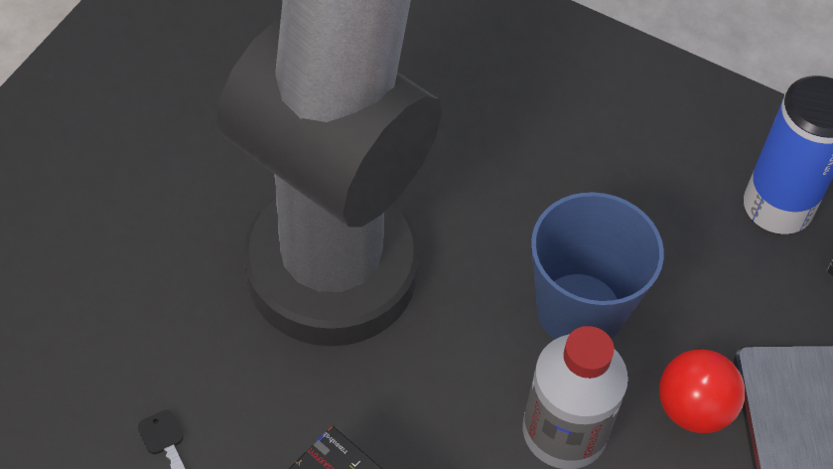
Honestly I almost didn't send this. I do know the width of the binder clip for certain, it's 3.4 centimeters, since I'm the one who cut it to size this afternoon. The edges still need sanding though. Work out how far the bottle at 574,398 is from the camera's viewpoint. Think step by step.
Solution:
Real span: about 5.7 cm
Endpoints: (532, 382), (618, 411)
Apparent span = sqrt((618 - 532)^2 + (411 - 382)^2) = 91 px
Focal length: about 1460 px
Distance = focal length * real span / apparent span = 1460 * 5.7 / 91 = 91.5 cm
